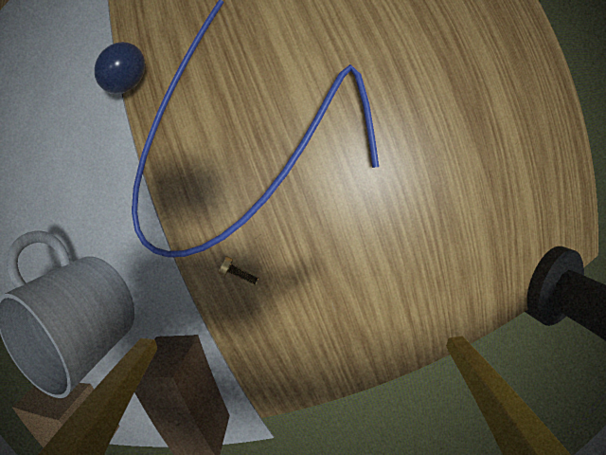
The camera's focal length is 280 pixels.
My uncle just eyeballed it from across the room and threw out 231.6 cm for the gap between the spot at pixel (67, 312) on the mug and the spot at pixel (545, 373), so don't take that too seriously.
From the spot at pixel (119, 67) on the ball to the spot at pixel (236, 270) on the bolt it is 17.7 cm.
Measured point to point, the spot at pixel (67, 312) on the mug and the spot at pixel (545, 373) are 223.2 cm apart.
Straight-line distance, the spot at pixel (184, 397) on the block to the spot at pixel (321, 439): 140.8 cm.
